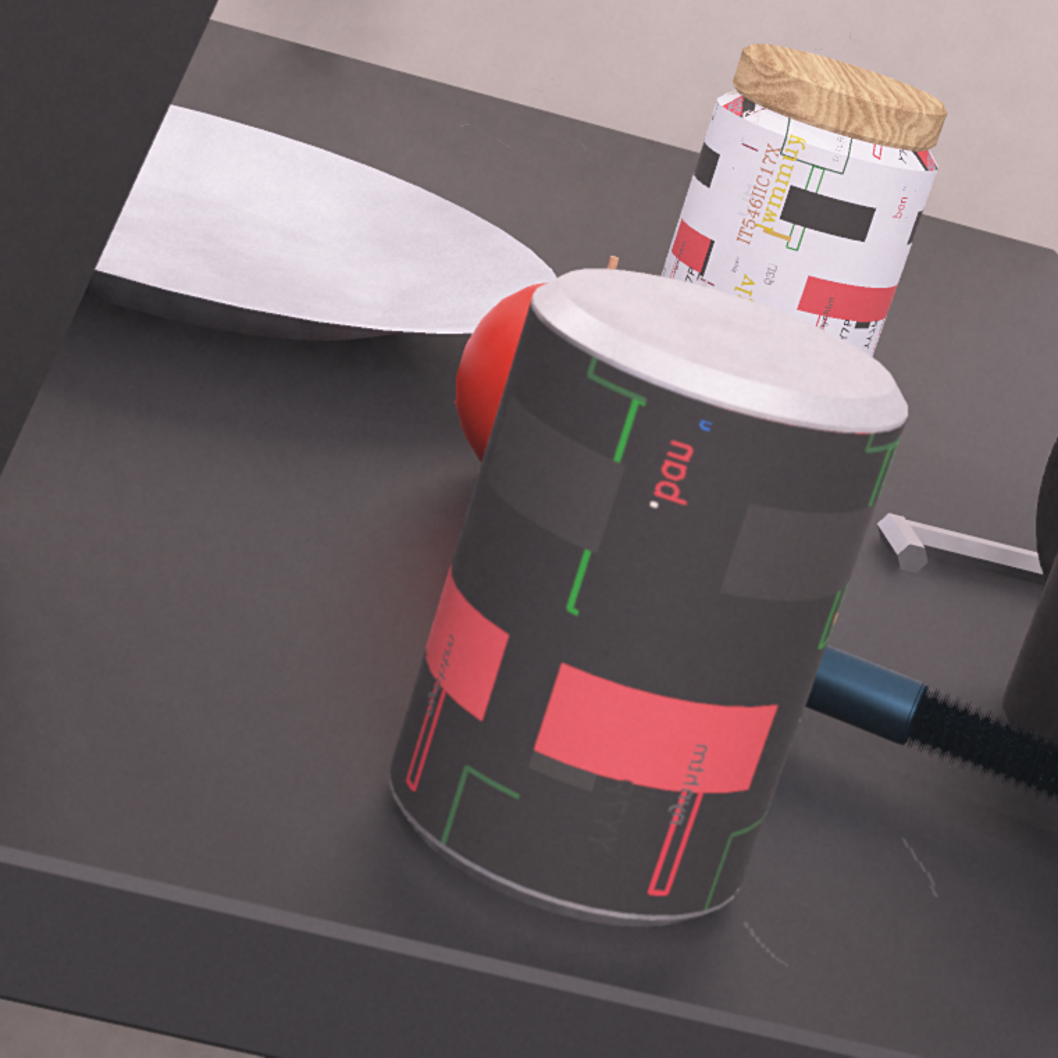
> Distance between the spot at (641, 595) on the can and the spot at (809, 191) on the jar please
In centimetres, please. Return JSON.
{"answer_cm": 37.7}
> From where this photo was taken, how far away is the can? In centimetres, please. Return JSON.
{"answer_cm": 45.5}
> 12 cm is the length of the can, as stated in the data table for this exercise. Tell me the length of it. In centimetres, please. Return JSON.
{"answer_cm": 12}
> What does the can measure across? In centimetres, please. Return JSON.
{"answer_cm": 6.9}
